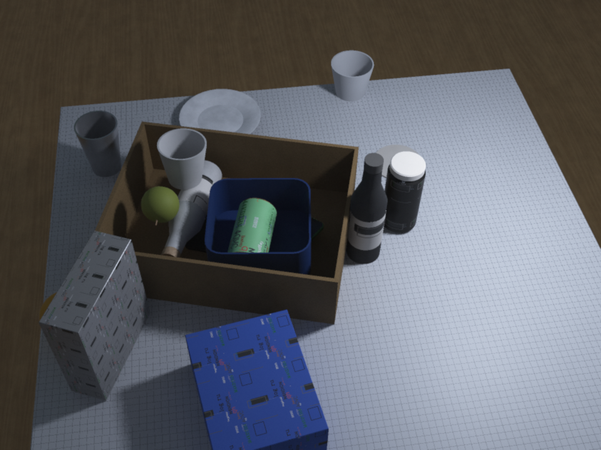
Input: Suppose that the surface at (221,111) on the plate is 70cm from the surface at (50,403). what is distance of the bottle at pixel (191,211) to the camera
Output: 130cm
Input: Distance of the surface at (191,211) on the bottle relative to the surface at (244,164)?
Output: 17cm
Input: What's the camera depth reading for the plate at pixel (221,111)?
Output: 158cm
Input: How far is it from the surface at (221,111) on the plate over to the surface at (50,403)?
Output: 70cm
